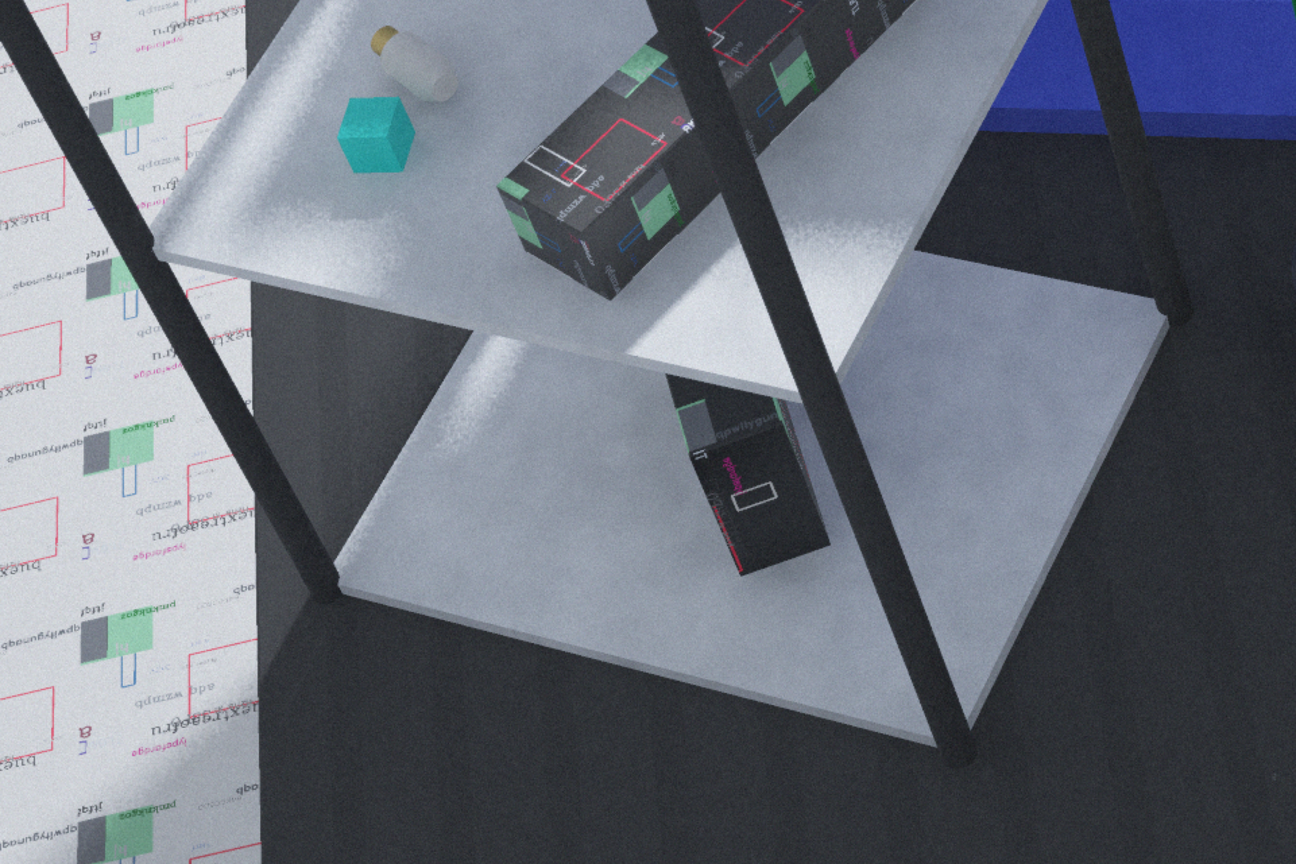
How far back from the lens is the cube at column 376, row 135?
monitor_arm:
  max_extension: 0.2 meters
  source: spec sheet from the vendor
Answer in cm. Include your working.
Physical size ~ 3.1 cm
Opposite edges: (337, 135), (413, 135)
Apparent size = 413 - 337 = 76 px
Focal length ~ 4240 px
Depth = focal length * physical size / apparent size = 4240 * 3.1 / 76 = 172.9 cm
